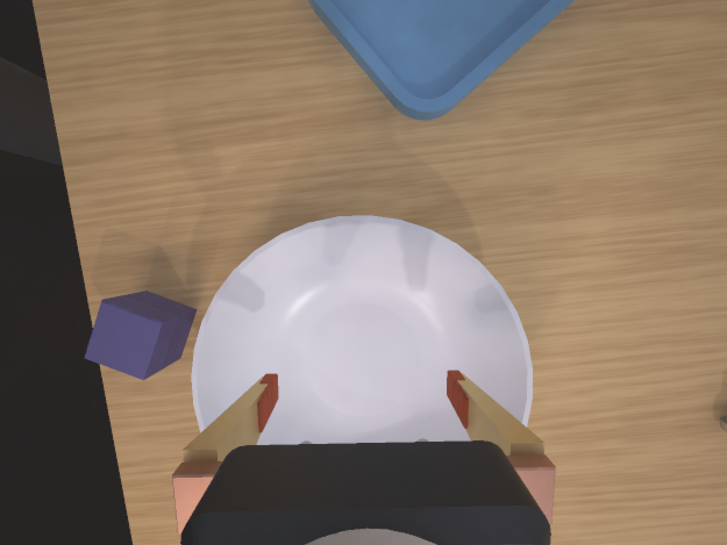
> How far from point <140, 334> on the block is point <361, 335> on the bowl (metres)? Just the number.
0.131
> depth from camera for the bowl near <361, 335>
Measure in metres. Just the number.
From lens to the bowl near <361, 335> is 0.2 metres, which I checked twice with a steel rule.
0.2
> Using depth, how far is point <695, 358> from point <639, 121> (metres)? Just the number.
0.156
